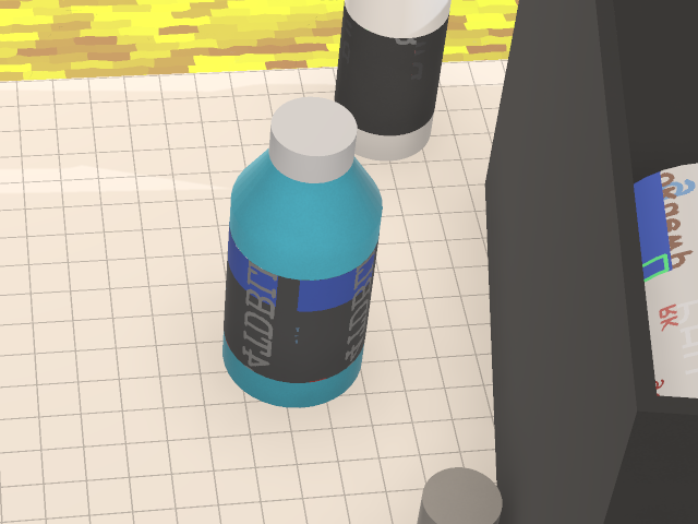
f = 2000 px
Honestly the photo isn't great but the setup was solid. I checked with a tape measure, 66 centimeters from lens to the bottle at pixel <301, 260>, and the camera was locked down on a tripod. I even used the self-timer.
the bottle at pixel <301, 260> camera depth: 66 centimeters
